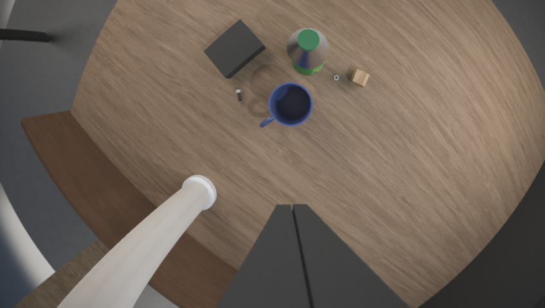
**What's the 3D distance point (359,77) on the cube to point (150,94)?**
Going straight from point (359,77) on the cube to point (150,94) covers 49.1 cm.

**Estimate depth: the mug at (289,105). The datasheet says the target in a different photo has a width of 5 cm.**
The camera is separated from the mug at (289,105) by 46 cm.

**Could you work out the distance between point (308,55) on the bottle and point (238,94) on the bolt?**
Going straight from point (308,55) on the bottle to point (238,94) on the bolt covers 20.3 cm.

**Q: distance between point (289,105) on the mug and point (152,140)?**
As the crow flies, point (289,105) on the mug to point (152,140) is 36 cm.

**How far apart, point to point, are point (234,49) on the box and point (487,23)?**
The distance from point (234,49) on the box to point (487,23) is 66.6 cm.

